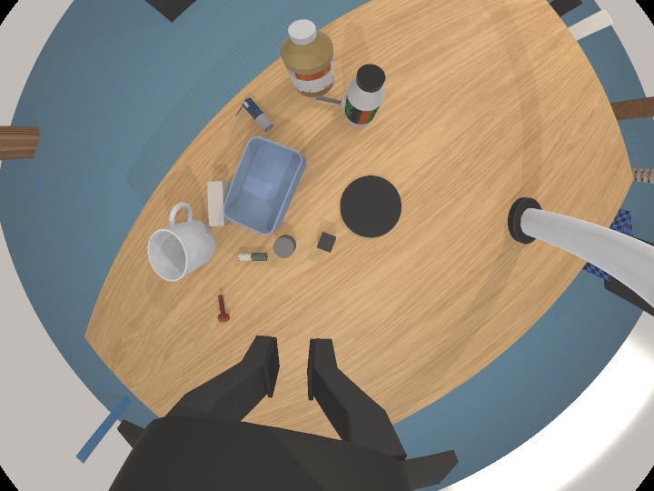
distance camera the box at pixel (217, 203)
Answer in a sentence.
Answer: The box at pixel (217, 203) is at a depth of 361 mm.
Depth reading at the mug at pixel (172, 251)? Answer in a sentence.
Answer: Measured from the camera, the mug at pixel (172, 251) is 385 mm away.
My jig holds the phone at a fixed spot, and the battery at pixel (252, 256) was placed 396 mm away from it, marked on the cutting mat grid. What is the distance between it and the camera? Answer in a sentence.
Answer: Along the camera's viewing axis, the battery at pixel (252, 256) is 396 mm out.
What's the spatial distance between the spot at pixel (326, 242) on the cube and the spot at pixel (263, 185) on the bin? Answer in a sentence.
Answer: The straight-line distance between the spot at pixel (326, 242) on the cube and the spot at pixel (263, 185) on the bin is 136 mm.
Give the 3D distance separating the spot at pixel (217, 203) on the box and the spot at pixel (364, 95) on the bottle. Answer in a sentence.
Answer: The distance from the spot at pixel (217, 203) on the box to the spot at pixel (364, 95) on the bottle is 269 mm.
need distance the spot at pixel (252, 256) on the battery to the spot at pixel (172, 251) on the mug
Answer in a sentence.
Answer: The distance from the spot at pixel (252, 256) on the battery to the spot at pixel (172, 251) on the mug is 159 mm.
